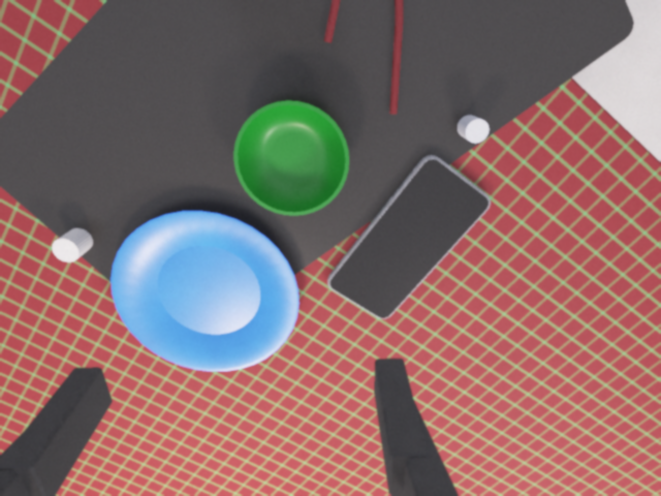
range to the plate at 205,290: 41 centimetres
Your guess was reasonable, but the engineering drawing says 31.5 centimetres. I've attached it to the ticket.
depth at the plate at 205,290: 31.5 centimetres
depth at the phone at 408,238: 29.3 centimetres
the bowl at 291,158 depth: 27.3 centimetres
